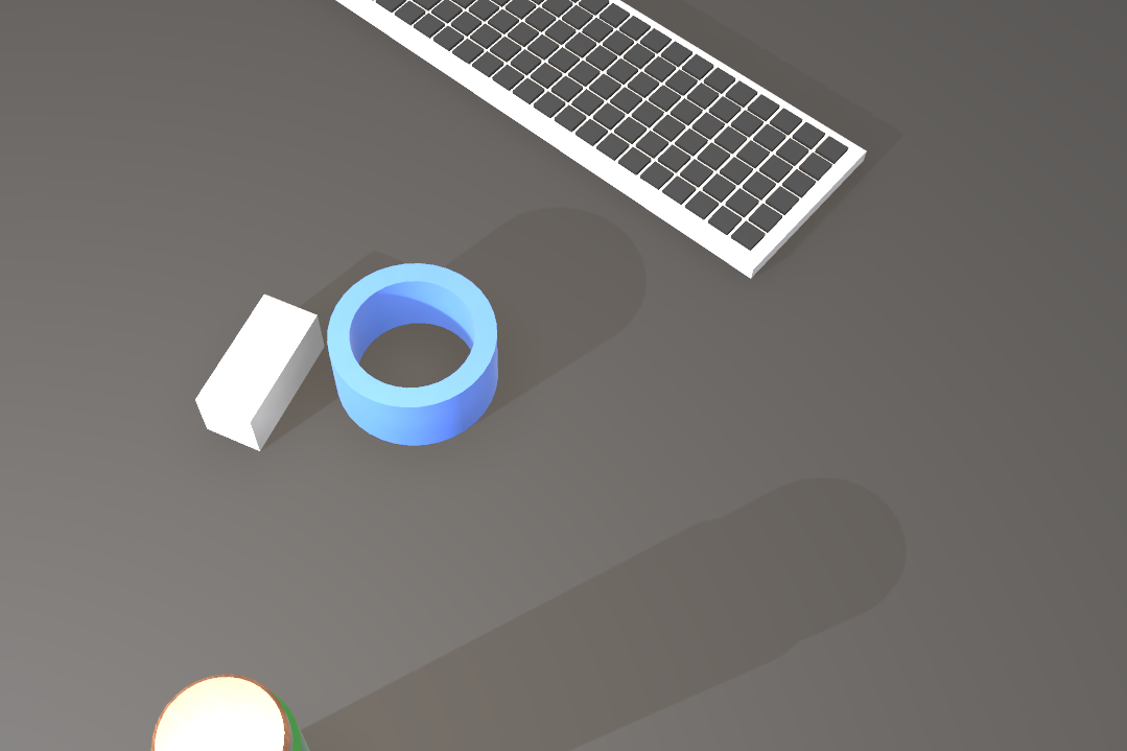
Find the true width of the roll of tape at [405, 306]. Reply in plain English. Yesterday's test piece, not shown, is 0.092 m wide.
0.099 m wide.
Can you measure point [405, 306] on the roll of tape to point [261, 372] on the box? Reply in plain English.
About 0.104 m.
